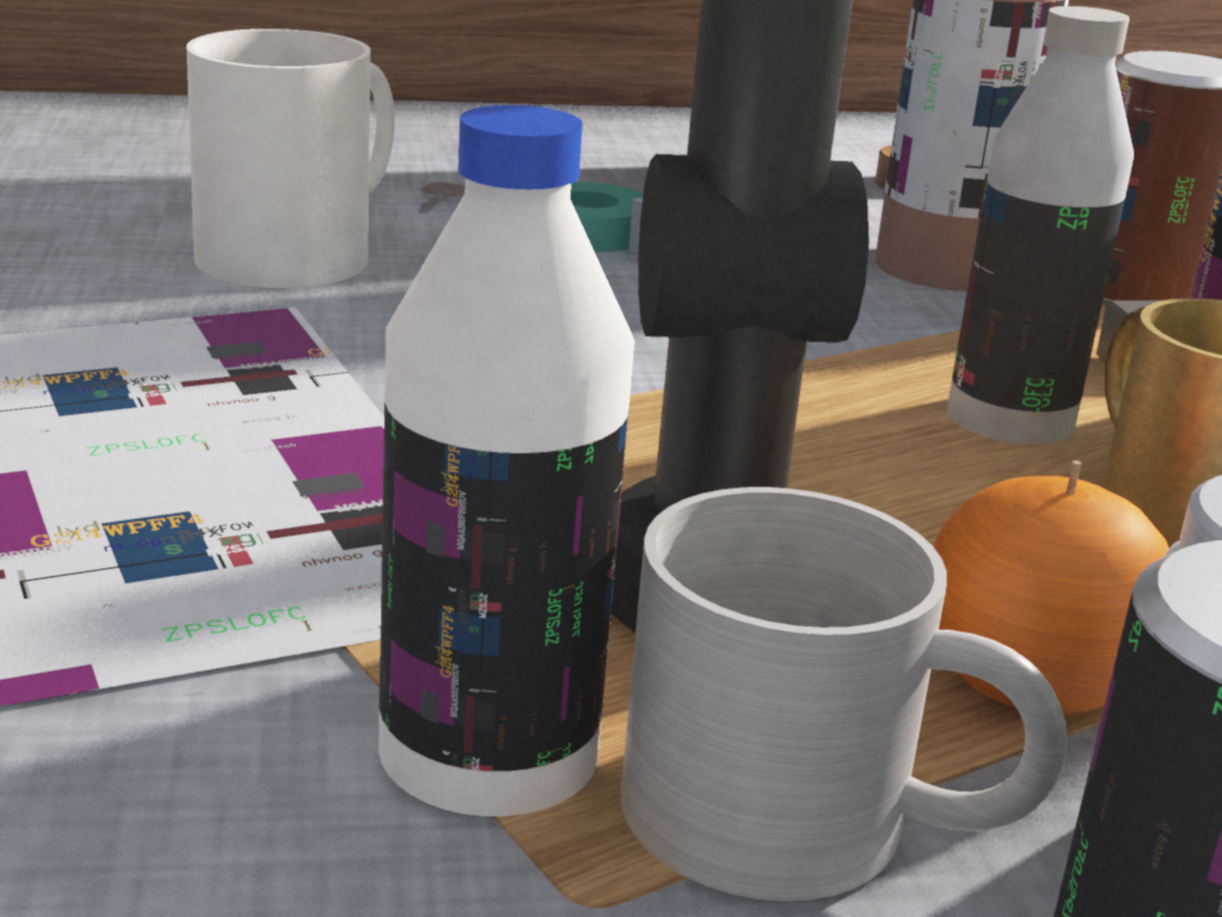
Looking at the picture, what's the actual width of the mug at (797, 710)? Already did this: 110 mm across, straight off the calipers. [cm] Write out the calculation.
Physical span ≈ 11.0 cm (your figure)
Answer: 11.0 cm
